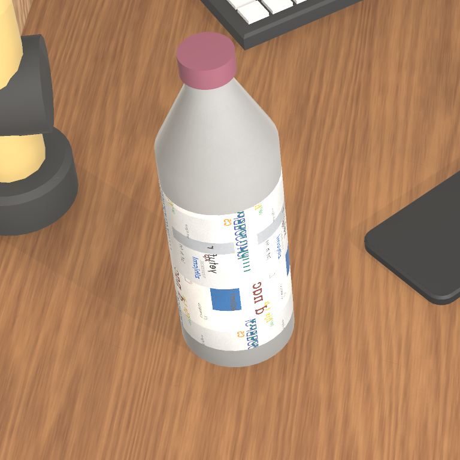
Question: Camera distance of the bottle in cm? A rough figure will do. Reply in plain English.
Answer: Looks like 96 centimetres.

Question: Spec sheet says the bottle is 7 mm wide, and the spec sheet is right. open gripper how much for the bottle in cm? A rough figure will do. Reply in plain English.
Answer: About 7 centimetres, going by the photo. Is 7 mm a typo?

